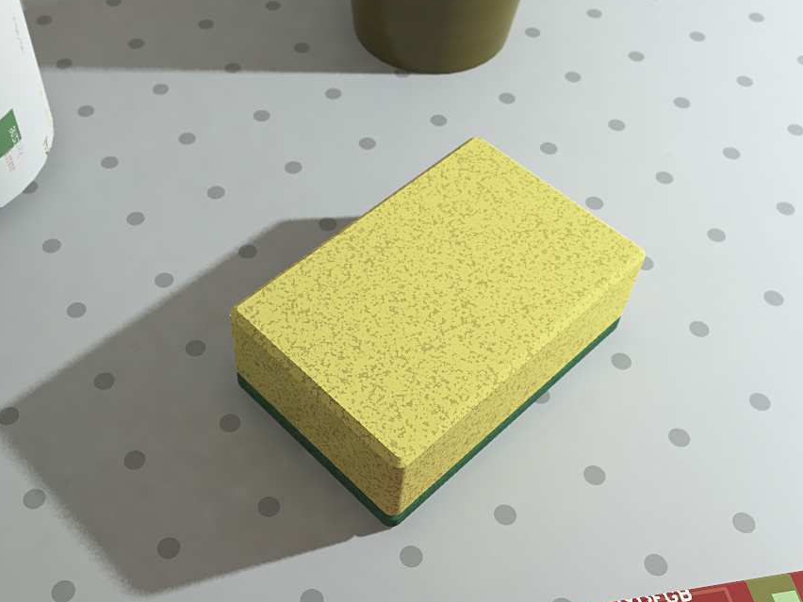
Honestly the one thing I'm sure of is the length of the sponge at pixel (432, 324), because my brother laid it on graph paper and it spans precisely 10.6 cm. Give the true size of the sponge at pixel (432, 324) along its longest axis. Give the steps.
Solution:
True size = 10.6 cm (from the question)
Answer: 10.6 cm
